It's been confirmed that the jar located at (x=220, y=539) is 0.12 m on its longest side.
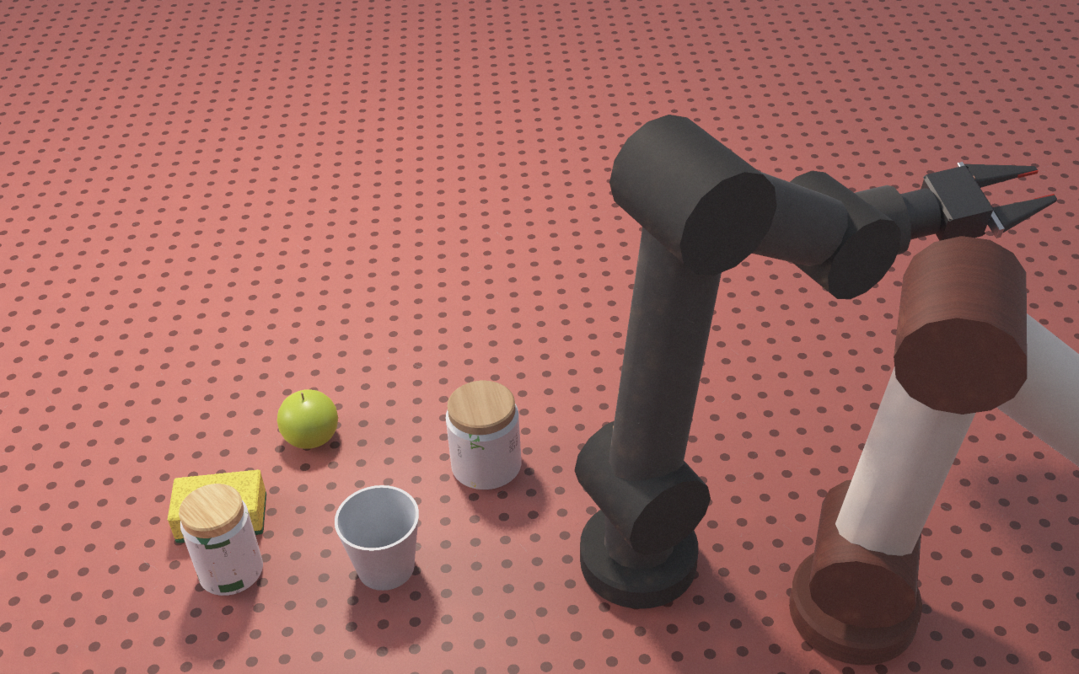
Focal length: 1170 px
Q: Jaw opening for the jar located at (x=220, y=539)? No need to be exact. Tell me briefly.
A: 0.07 m
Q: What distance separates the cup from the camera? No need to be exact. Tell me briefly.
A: 1.27 m from the camera.
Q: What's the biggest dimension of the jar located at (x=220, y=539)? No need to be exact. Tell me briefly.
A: 0.12 m end to end.
